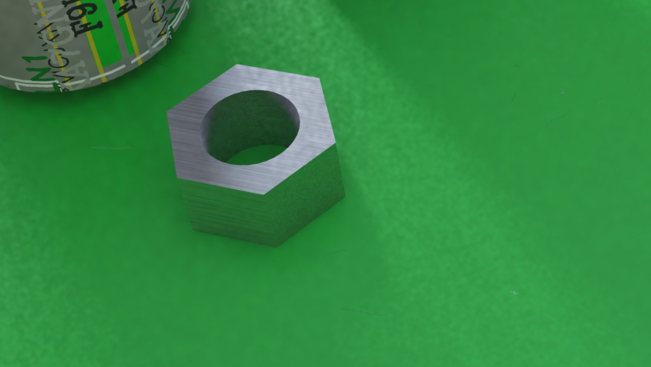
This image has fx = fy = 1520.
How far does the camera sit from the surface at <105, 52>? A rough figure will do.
It's 40 centimetres away.

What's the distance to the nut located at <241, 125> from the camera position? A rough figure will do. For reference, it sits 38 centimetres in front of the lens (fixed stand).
38 centimetres from the camera.

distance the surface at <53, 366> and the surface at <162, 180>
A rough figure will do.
Straight line: 6 centimetres.

